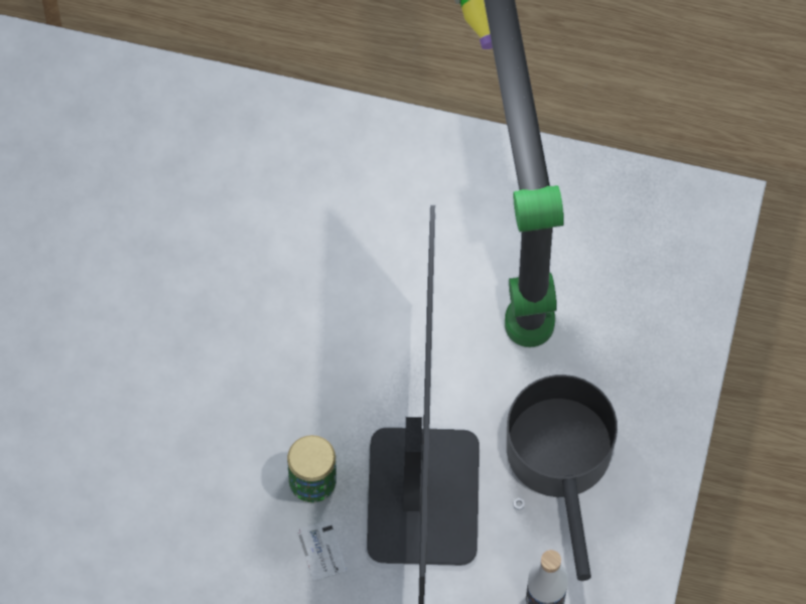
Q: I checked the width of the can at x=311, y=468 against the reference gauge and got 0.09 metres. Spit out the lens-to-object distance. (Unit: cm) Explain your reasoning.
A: Actual span ≈ 9.0 cm (given)
Edges: (288, 469), (336, 469)
Apparent span = 336 − 288 = 48 px
Focal length ≈ 3510 px
Distance = focal length × actual span ÷ apparent span = 3510 × 9.0 ÷ 48 = 658.1 cm
